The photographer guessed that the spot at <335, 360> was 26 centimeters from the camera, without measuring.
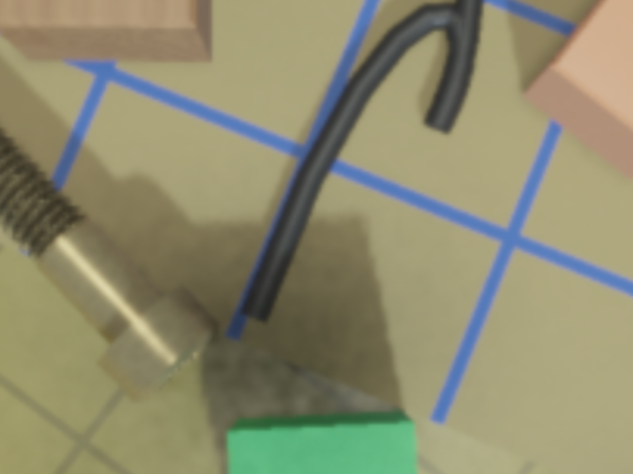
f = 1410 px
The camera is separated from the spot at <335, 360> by 31.6 centimeters.
